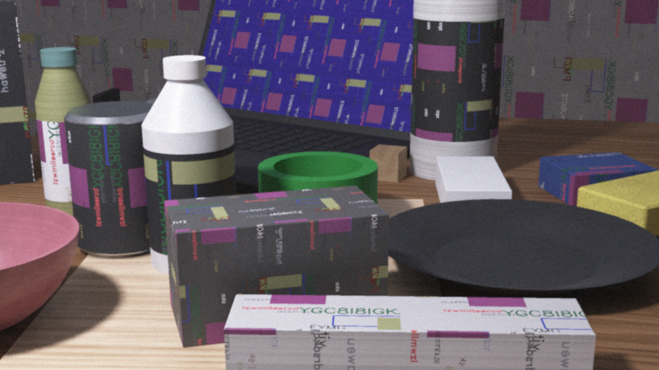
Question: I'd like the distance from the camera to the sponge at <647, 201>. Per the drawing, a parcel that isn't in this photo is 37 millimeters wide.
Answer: 739 millimeters

